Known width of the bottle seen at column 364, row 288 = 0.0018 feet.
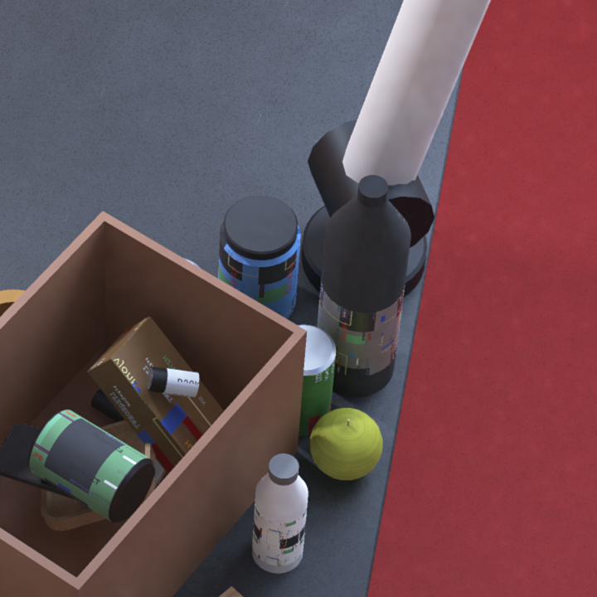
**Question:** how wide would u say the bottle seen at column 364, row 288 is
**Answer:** That 0.0018 feet doesn't fit this picture. I'd estimate 0.3 feet.

